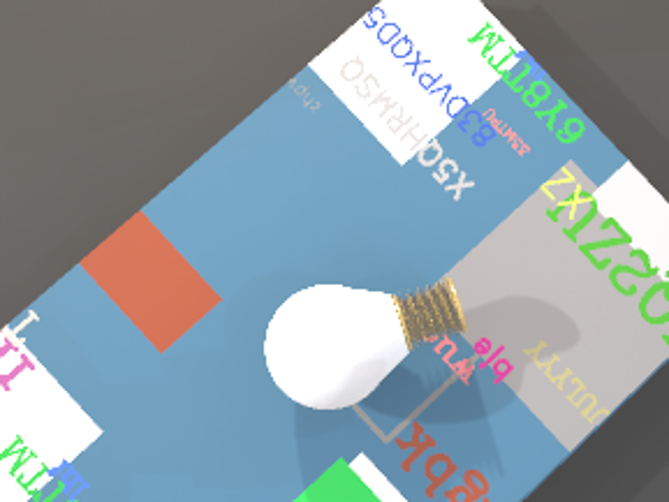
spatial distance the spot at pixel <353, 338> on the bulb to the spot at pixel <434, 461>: 5.3 centimeters
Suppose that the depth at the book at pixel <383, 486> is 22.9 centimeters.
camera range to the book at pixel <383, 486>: 22.9 centimeters
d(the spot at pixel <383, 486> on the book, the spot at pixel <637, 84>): 15.8 centimeters
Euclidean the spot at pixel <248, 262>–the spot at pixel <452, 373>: 6.9 centimeters
